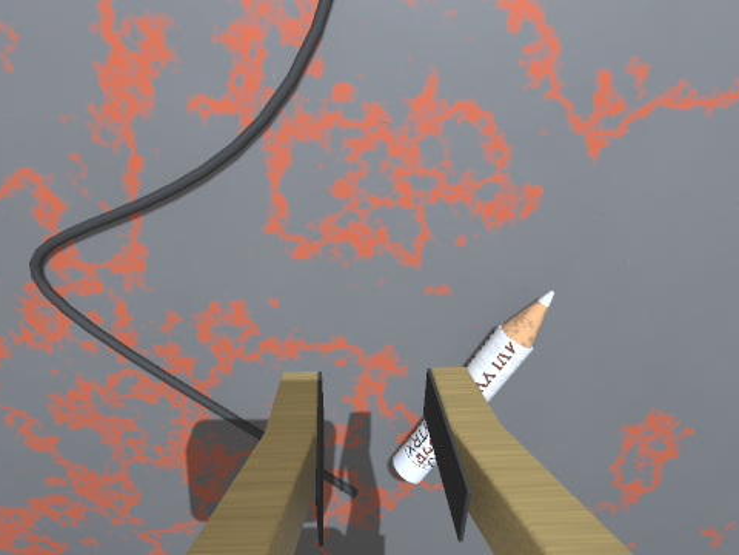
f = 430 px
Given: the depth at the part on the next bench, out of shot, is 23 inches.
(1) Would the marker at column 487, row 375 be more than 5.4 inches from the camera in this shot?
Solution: Yes.
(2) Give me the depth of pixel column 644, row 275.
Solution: 8.2 inches.
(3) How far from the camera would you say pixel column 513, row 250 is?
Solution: 7.9 inches.
